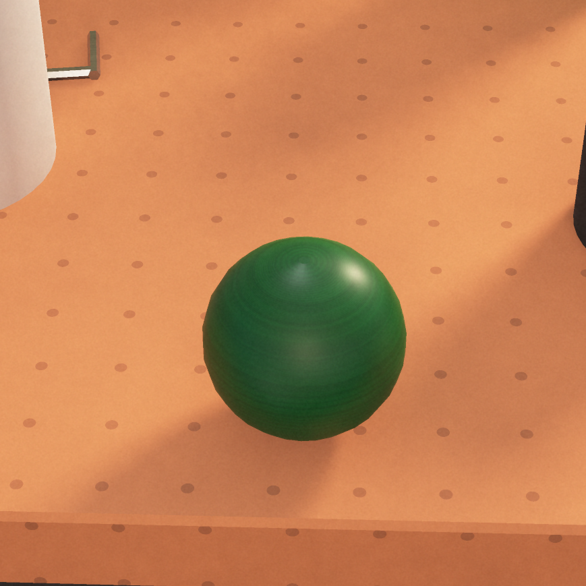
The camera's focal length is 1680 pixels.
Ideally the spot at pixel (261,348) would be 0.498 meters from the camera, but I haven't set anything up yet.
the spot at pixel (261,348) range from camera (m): 0.442
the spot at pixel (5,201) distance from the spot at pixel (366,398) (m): 0.167
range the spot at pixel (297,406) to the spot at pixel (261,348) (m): 0.018
